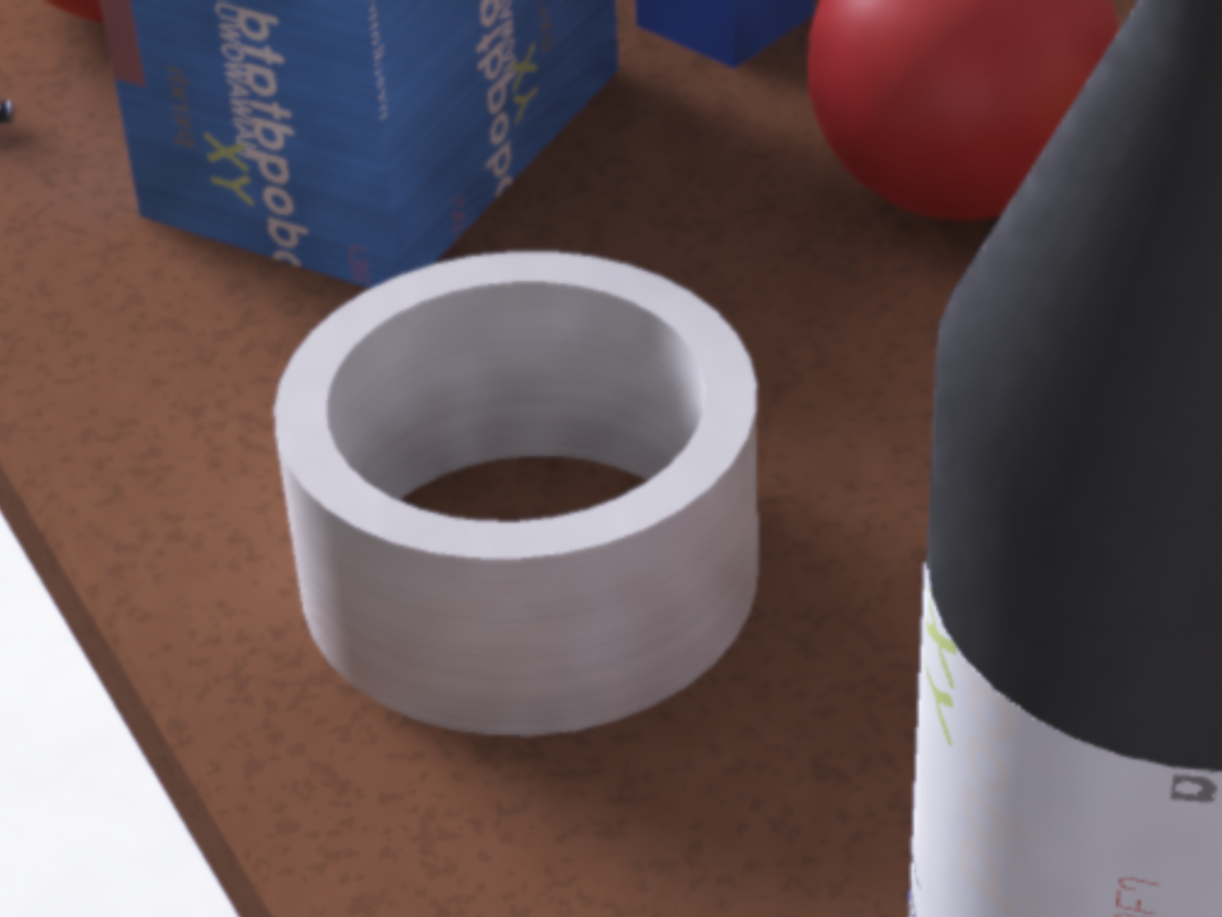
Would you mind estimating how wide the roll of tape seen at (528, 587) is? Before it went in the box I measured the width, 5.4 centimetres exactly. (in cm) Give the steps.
Real size ≈ 5.4 cm (from the question)
There's nothing to calculate: the width is 5.4 cm.
